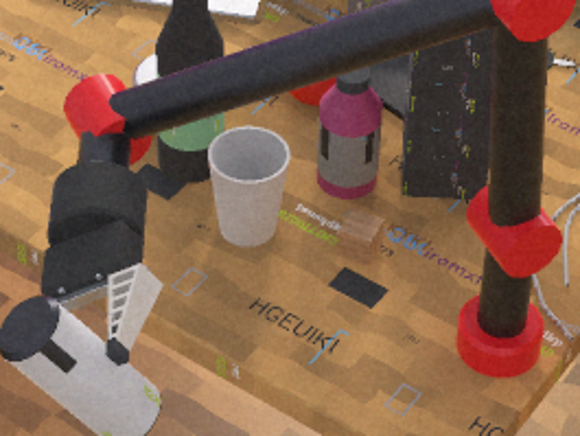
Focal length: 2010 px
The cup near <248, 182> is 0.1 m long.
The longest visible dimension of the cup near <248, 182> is 0.1 m.
